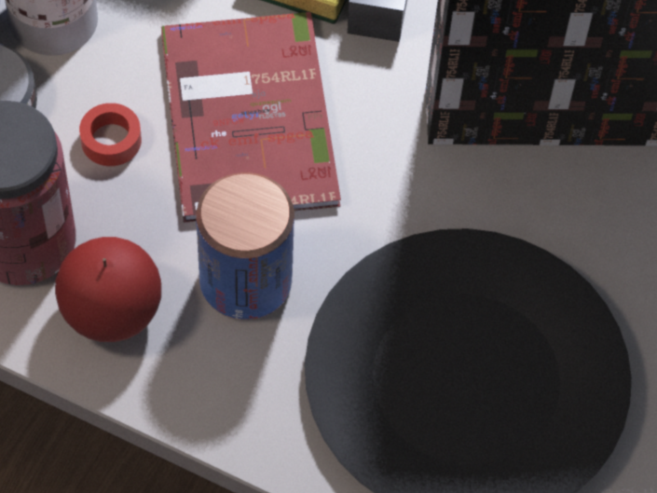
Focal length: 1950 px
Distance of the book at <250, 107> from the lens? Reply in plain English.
About 163cm.
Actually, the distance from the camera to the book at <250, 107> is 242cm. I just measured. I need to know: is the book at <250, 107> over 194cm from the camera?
Yes
